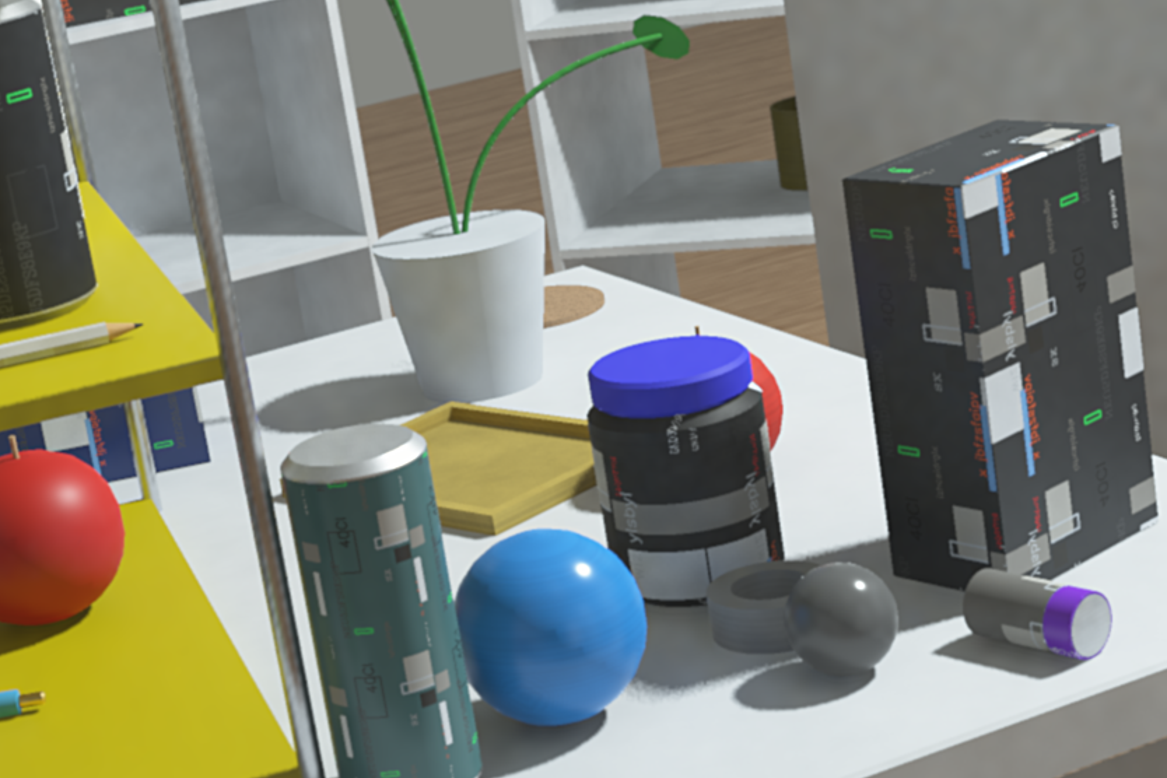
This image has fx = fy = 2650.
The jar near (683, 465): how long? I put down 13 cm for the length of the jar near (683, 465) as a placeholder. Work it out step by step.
Depth ≈ 110.7 cm
Edges: (664, 339), (705, 605)
Size in the image = sqrt((705 - 664)^2 + (605 - 339)^2) = 269 px
Real size = depth * size in the image / focal length = 110.7 * 269 / 2650 = 11.2 cm
